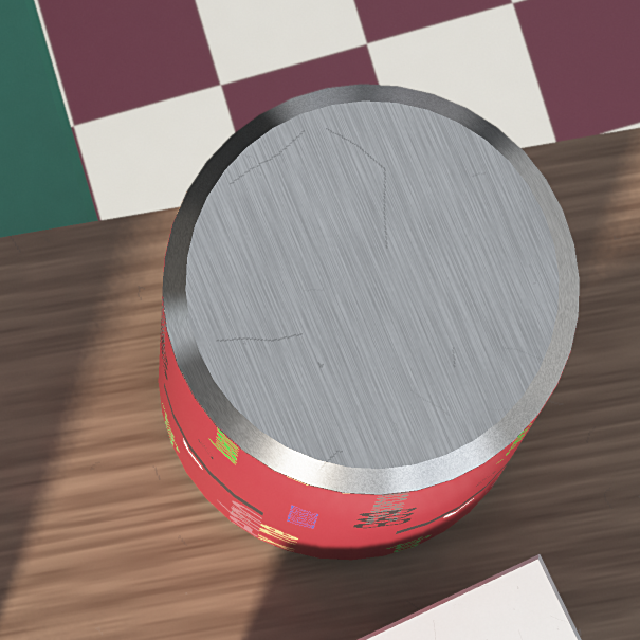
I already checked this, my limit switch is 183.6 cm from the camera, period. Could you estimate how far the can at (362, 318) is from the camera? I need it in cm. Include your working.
Actual size: about 7.3 cm
Opposite edges: (180, 207), (528, 428)
Size in pixels = sqrt((528 - 180)^2 + (428 - 207)^2) = 412 px
Focal length: about 4330 px
Depth = focal length * actual size / size in pixels = 4330 * 7.3 / 412 = 76.7 cm
